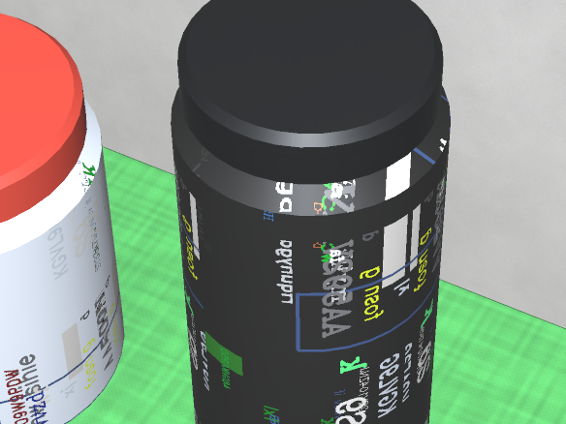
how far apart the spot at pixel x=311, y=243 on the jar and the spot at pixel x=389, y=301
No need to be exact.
approx. 3 cm
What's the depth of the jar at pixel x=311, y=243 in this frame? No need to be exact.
approx. 40 cm
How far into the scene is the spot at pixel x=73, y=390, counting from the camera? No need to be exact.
approx. 50 cm
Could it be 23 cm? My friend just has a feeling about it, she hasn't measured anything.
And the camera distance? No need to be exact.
approx. 50 cm
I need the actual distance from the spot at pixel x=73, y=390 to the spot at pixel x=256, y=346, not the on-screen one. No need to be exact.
approx. 9 cm
